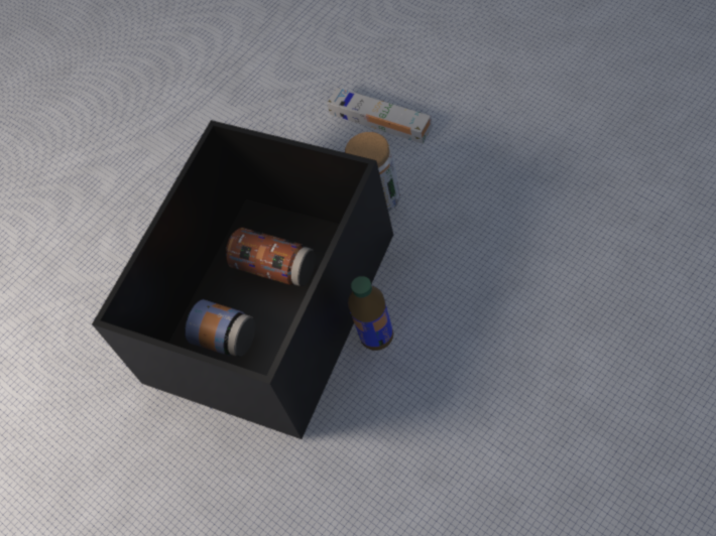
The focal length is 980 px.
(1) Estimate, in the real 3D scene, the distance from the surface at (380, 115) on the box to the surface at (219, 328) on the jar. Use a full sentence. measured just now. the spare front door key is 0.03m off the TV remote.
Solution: In the real scene, the surface at (380, 115) on the box and the surface at (219, 328) on the jar are separated by 0.52m, point to point.
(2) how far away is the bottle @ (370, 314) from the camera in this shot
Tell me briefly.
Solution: The z-distance from the camera to the bottle @ (370, 314) is 1.51m.
